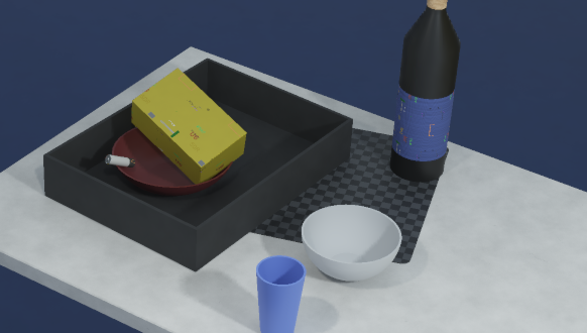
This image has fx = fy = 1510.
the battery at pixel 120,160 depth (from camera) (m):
2.31
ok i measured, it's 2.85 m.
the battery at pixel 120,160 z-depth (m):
2.85
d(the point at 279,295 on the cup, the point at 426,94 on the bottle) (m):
0.59
